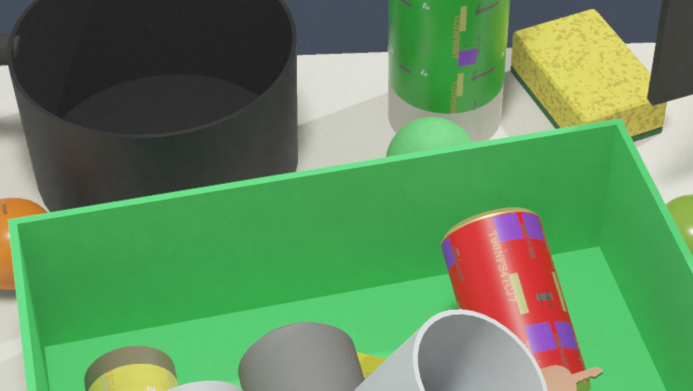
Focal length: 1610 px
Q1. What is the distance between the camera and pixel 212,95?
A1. 126 centimetres.

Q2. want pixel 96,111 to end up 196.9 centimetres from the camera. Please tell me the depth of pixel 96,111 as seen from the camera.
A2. 124.9 centimetres.

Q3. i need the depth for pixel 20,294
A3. 96.1 centimetres.

